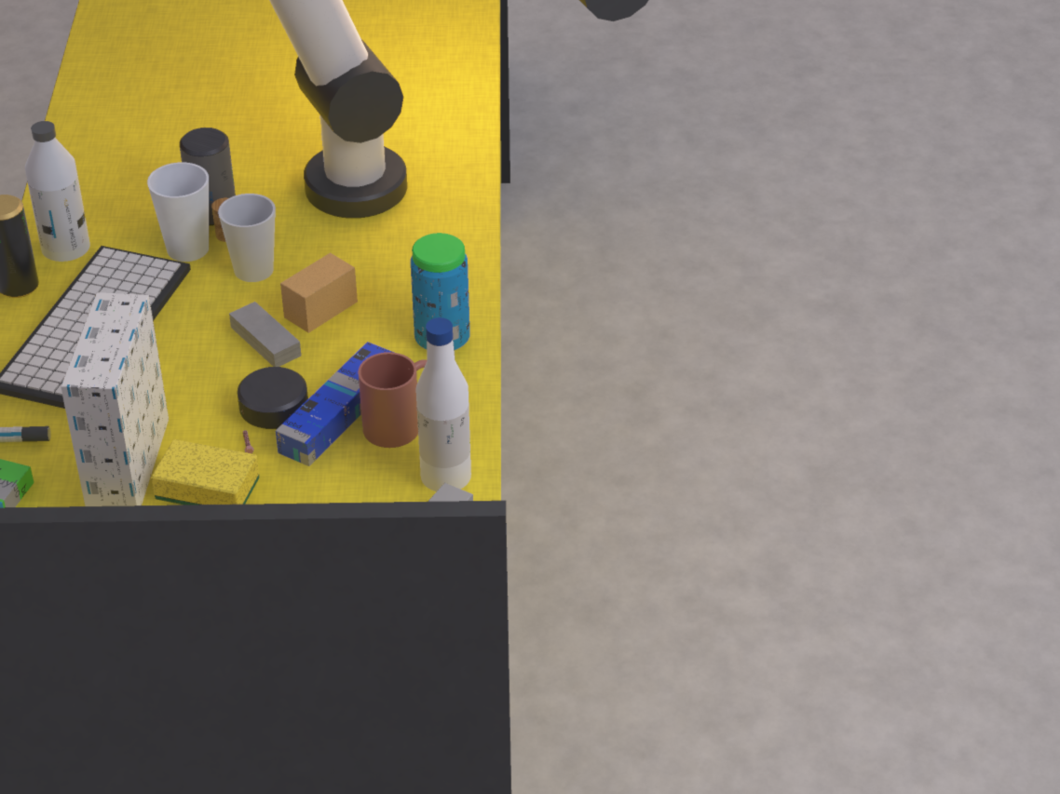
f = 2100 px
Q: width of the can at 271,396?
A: 9 centimetres
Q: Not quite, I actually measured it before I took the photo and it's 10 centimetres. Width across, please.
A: 10 centimetres
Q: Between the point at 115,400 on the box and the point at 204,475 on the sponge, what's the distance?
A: 19 centimetres
